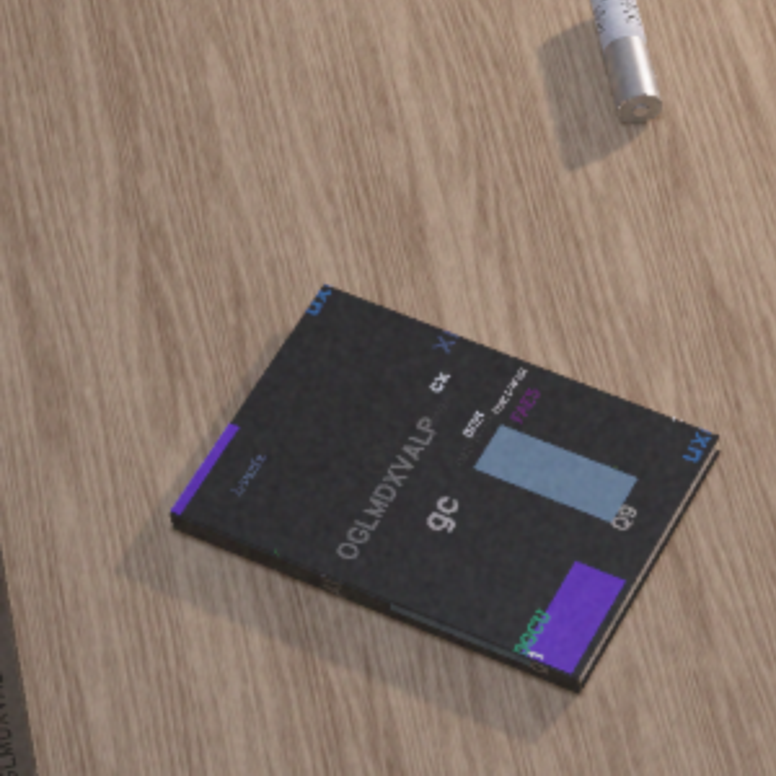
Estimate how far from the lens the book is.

1.7 m.

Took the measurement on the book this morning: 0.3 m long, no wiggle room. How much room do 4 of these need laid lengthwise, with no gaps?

1.2 m.

